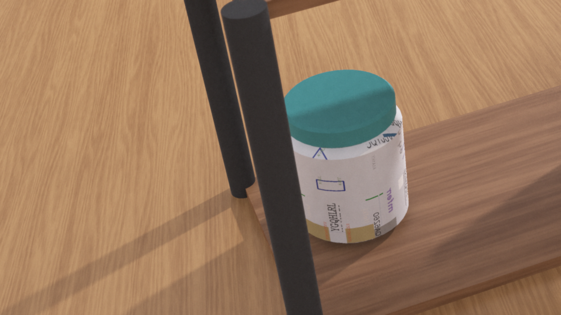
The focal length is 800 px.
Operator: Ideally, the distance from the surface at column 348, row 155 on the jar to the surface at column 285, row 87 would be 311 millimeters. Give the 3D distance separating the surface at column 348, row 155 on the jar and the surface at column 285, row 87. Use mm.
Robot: 256 millimeters
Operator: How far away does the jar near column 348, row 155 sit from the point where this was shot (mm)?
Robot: 496 millimeters
